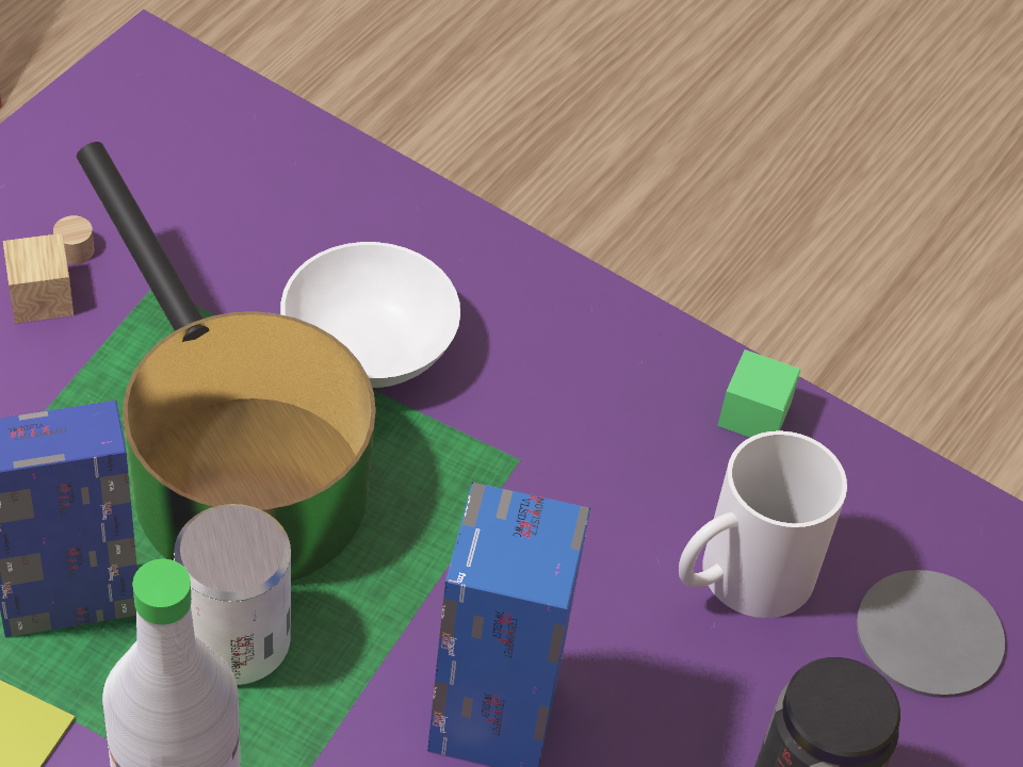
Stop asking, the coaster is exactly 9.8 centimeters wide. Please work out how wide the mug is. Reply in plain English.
7.9 centimeters wide.
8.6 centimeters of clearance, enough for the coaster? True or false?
false
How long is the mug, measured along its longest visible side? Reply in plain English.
It's 12.8 centimeters long.
